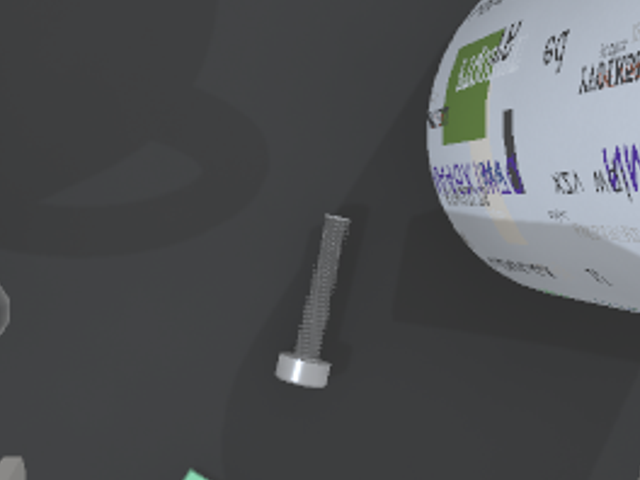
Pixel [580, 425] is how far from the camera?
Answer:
Roughly 24 cm
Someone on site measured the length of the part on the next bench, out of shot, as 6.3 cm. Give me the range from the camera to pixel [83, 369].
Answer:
Roughly 21.7 cm
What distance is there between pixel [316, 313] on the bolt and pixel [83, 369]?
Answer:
Roughly 5.3 cm
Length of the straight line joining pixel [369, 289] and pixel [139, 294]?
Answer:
Roughly 5.2 cm
